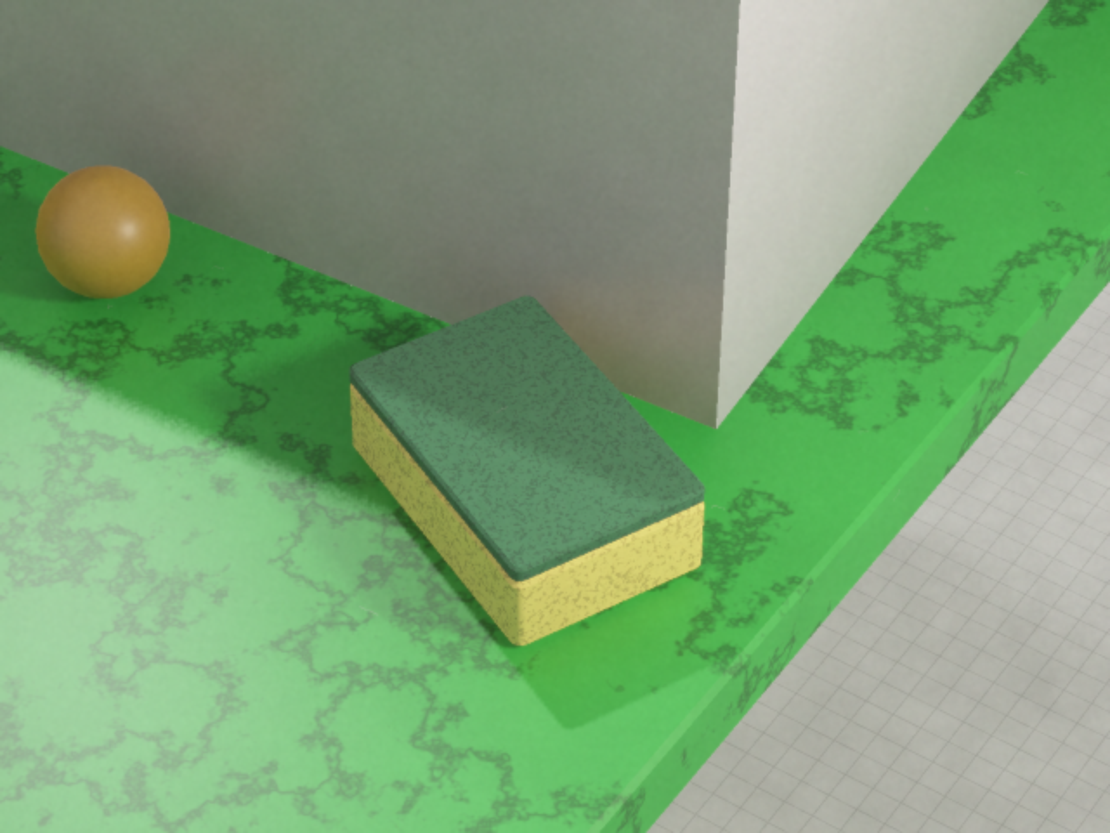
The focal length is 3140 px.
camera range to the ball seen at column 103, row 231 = 992 millimeters
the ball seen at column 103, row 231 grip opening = 42 millimeters
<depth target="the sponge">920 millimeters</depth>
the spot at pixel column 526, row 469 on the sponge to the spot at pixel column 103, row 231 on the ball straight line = 171 millimeters
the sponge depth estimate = 920 millimeters
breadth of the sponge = 72 millimeters
